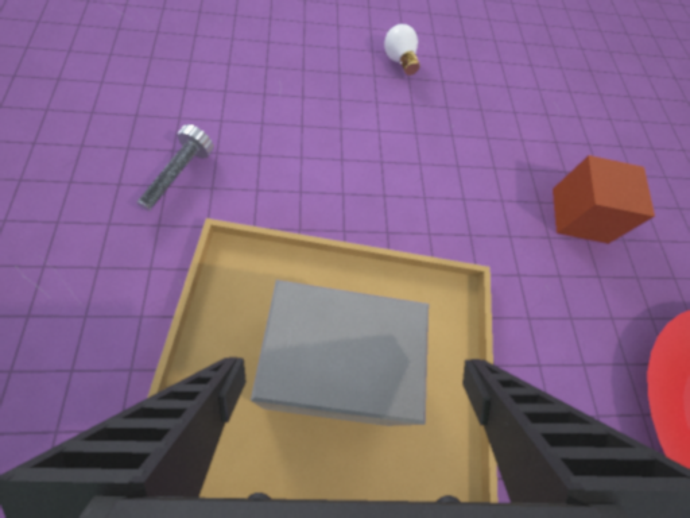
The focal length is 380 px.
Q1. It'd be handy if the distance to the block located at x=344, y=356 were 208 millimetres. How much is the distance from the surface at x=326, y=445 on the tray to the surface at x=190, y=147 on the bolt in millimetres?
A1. 209 millimetres

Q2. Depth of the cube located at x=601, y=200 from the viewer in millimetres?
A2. 252 millimetres

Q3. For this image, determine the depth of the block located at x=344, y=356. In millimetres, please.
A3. 157 millimetres

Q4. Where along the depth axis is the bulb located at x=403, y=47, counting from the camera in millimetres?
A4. 320 millimetres

